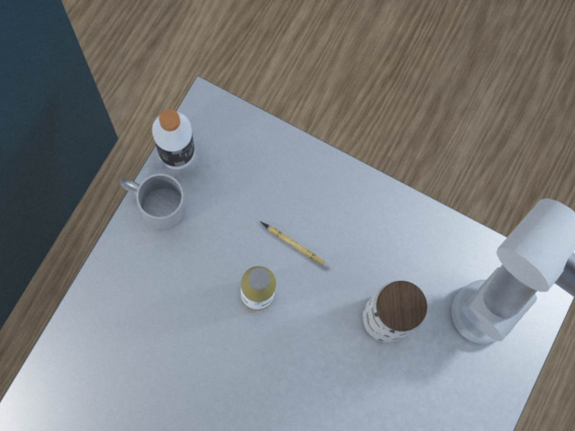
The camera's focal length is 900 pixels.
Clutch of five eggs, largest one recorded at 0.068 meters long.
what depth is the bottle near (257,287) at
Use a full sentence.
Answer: The range from the camera to the bottle near (257,287) is 1.267 meters.
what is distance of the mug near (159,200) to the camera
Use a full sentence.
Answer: The camera sees the mug near (159,200) at a depth of 1.44 meters.
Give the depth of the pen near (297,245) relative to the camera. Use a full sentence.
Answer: Seen from the camera, the pen near (297,245) lies at a depth of 1.428 meters.
